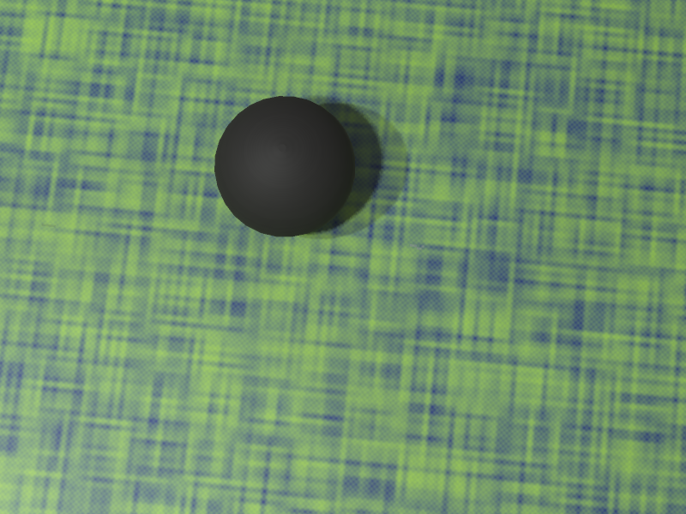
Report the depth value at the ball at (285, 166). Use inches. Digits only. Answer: 14.4
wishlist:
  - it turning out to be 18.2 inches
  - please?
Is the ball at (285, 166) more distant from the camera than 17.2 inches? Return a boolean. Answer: false
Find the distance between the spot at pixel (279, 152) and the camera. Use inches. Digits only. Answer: 14.4
